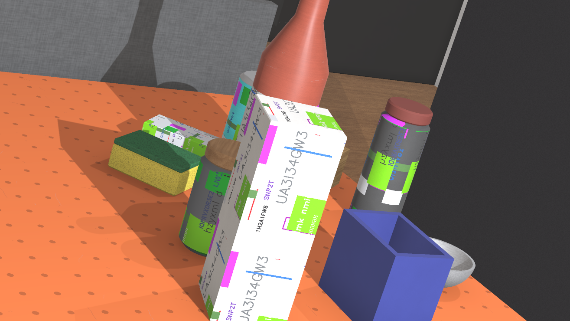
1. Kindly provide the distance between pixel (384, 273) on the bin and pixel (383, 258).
1.5 centimetres
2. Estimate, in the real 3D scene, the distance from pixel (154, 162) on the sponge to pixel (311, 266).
21.9 centimetres
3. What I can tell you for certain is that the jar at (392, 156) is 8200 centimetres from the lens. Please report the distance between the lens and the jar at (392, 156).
8200 centimetres can't be right. It looks like about 145.1 centimetres.
